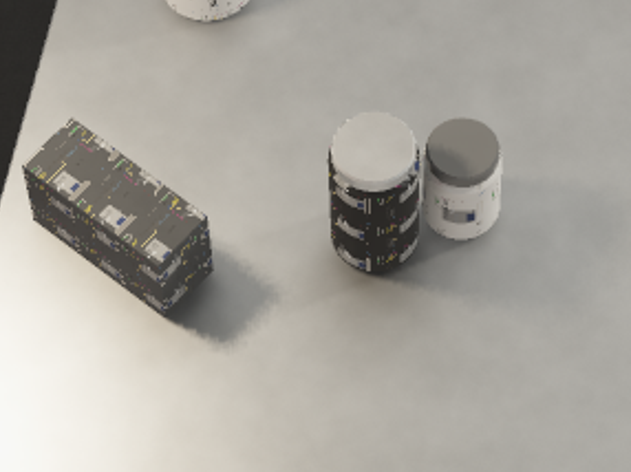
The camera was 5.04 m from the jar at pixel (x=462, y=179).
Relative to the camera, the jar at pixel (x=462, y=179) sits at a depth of 5.04 m.
